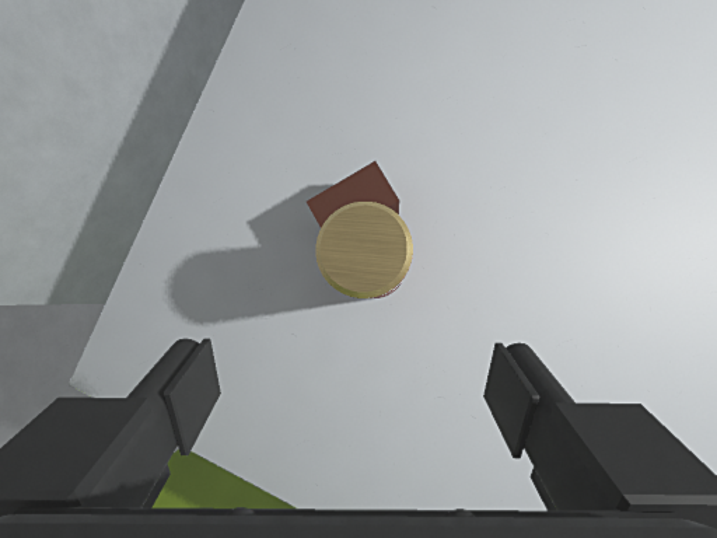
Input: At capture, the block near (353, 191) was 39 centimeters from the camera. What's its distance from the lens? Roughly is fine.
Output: 39 centimeters
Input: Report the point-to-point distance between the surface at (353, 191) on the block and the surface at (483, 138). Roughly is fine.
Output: 21 centimeters
